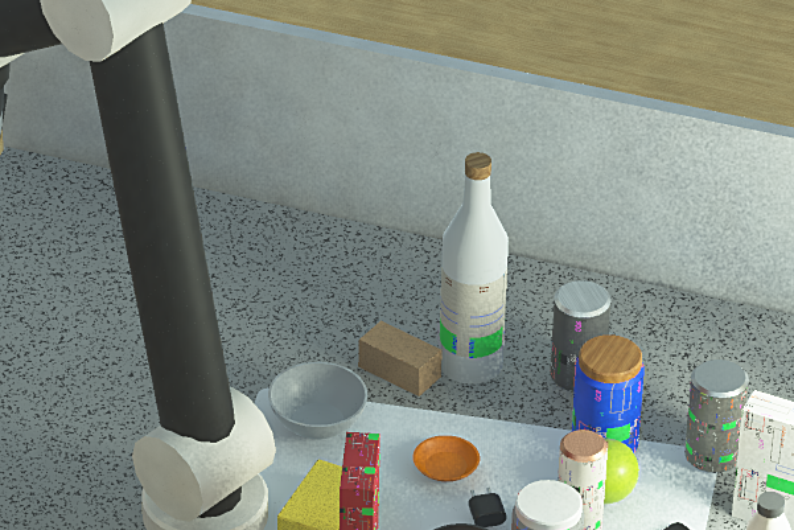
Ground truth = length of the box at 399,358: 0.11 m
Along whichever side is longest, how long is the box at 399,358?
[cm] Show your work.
Real size = 11.0 cm (from the question)
So the length is 11.0 cm.
